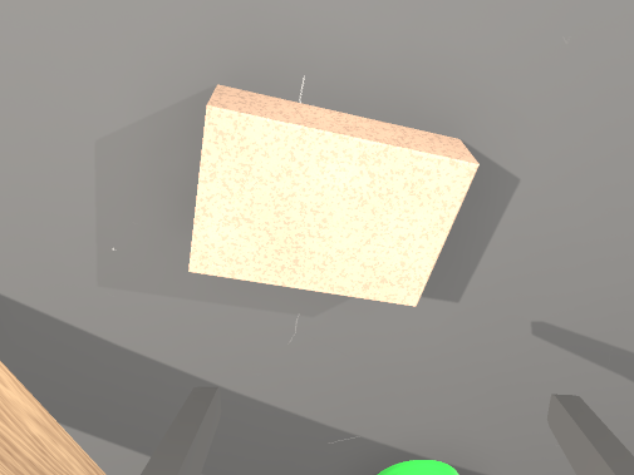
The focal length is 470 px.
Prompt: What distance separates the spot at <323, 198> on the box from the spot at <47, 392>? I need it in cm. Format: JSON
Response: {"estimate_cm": 22}

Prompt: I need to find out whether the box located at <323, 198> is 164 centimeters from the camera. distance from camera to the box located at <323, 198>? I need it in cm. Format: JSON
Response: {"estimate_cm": 19}

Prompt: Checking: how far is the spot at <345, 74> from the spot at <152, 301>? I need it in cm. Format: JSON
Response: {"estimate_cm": 15}

